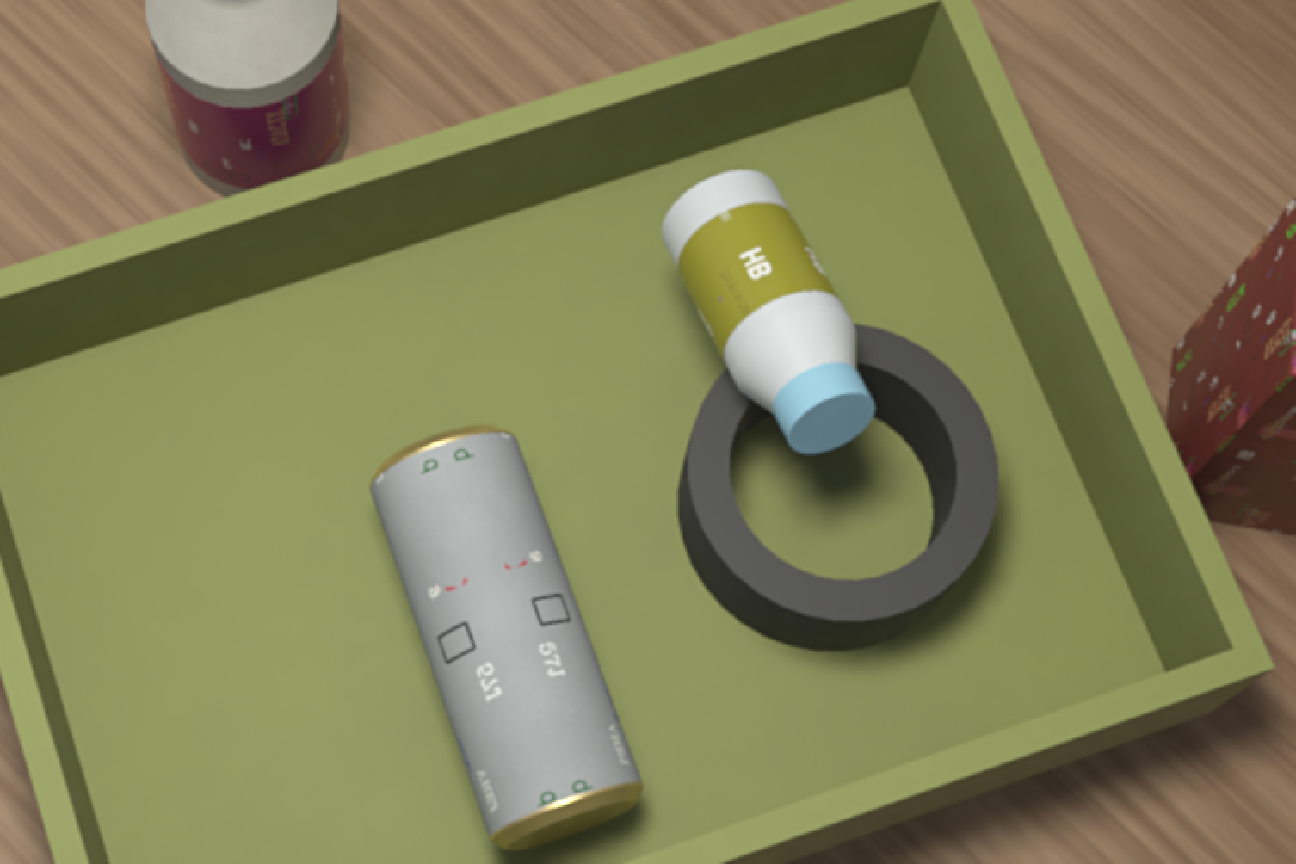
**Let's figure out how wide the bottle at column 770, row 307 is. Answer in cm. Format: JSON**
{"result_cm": 4.2}

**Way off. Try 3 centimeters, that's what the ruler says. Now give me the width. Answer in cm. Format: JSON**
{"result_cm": 3}

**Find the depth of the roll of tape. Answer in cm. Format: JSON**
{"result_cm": 60.5}

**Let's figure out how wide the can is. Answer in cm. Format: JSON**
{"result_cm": 3.7}

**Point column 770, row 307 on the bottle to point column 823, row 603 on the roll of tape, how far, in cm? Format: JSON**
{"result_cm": 7.1}

